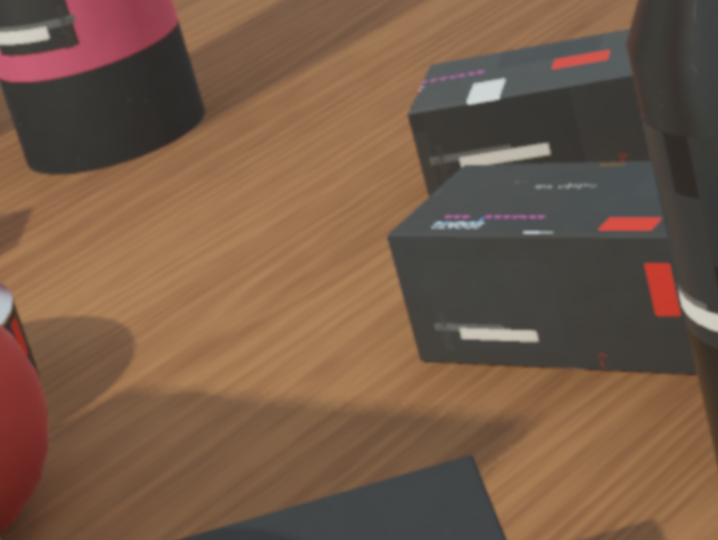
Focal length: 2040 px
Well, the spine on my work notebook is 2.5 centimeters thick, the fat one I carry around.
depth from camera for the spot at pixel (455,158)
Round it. 65 centimeters.
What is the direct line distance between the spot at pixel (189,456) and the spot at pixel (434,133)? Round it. 15 centimeters.
